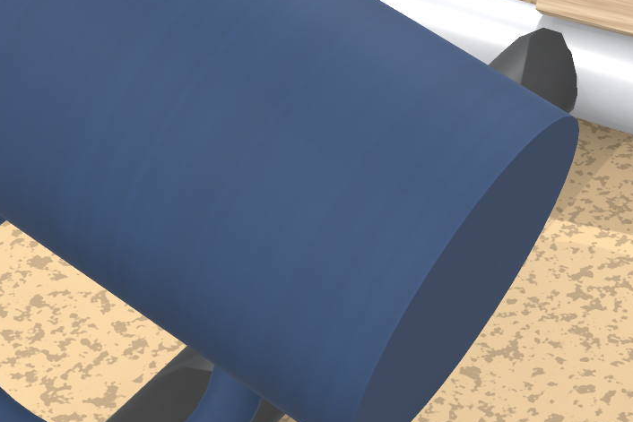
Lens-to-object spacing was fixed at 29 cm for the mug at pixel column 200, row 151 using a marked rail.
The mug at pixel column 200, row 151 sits 29 cm from the camera.
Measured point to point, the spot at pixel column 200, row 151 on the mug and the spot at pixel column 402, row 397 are 6.6 cm apart.
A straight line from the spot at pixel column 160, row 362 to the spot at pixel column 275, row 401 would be 10.4 cm long.
